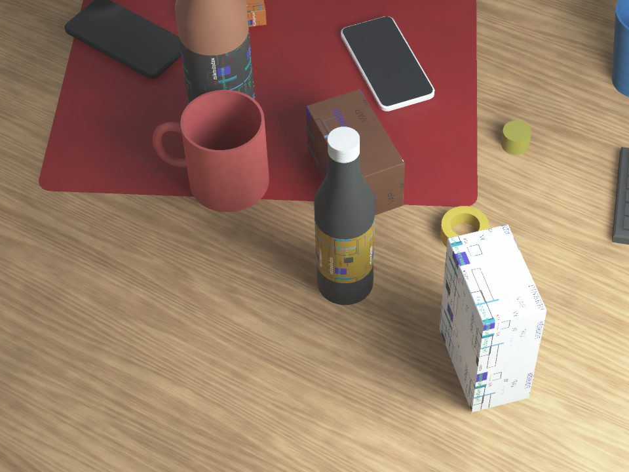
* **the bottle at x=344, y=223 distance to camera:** 1.31 m.
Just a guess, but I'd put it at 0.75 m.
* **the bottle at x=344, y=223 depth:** 1.31 m.
